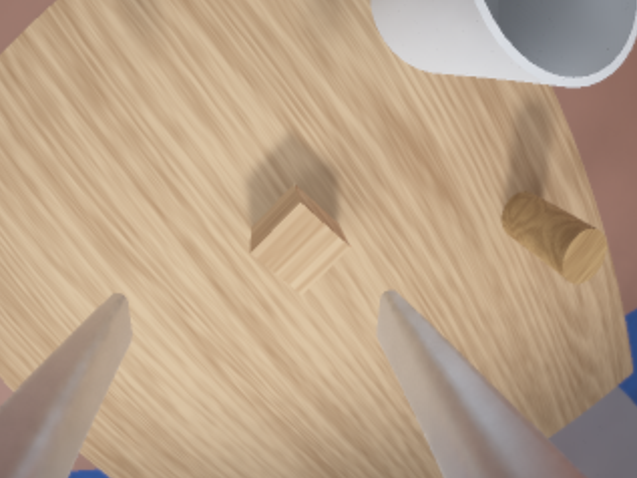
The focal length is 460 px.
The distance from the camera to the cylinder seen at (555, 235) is 20cm.
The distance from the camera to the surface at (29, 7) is 18cm.
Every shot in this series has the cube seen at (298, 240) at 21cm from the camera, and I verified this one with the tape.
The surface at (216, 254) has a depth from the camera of 24cm.
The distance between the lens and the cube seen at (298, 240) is 21cm.
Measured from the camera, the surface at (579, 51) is 14cm away.
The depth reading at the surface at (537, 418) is 33cm.
